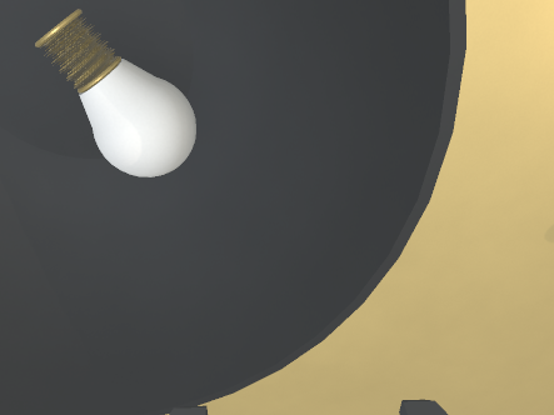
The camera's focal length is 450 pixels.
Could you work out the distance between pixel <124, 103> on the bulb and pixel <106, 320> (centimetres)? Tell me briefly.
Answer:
Roughly 8 cm.
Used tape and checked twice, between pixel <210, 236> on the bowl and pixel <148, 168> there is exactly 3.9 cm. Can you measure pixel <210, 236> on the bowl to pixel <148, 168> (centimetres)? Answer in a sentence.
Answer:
I get 3.9 cm.
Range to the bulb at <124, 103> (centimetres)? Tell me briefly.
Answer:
13 cm from the camera.
